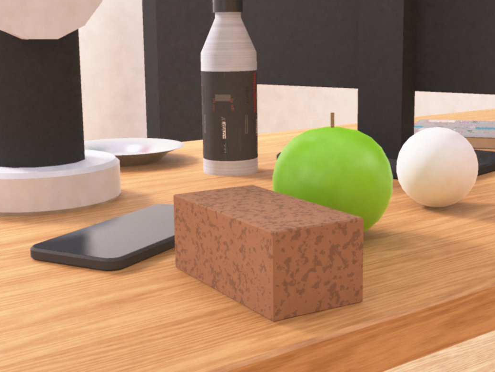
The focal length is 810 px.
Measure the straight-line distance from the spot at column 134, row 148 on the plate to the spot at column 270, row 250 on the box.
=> around 59.4 centimetres
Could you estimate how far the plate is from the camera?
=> around 96.8 centimetres
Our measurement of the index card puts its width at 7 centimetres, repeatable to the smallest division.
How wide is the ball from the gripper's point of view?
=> around 6.3 centimetres
